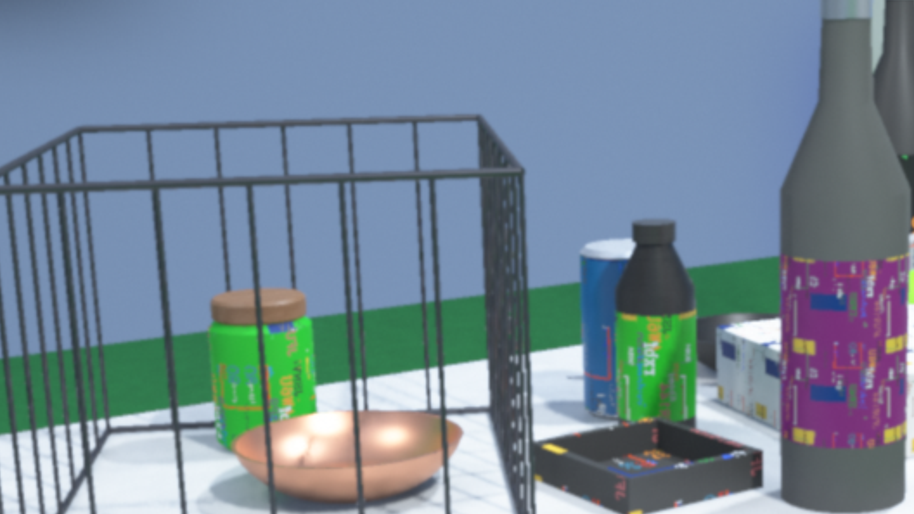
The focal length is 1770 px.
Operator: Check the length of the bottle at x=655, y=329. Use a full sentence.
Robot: The overall length of the bottle at x=655, y=329 works out to 13.2 centimeters.
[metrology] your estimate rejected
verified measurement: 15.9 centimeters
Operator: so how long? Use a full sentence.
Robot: The span of the bottle at x=655, y=329 along its longest direction is 15.9 centimeters.
